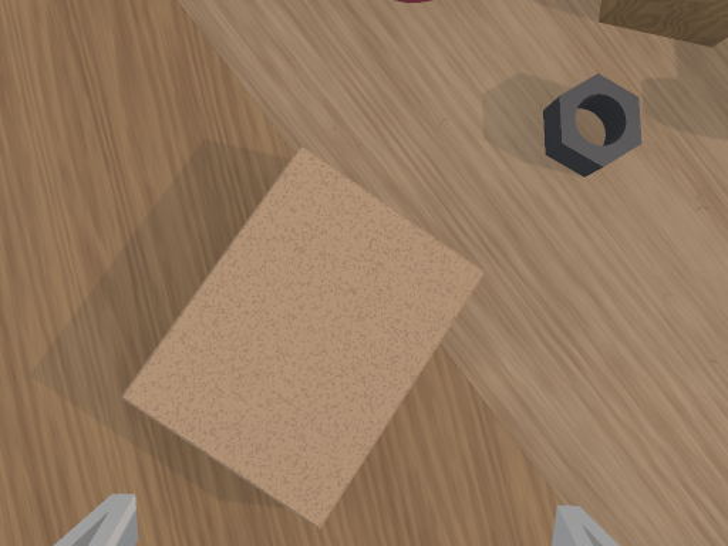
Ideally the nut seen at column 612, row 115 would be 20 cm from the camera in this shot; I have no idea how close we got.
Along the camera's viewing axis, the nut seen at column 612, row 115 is 26.8 cm out.
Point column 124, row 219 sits 25.2 cm from the camera.
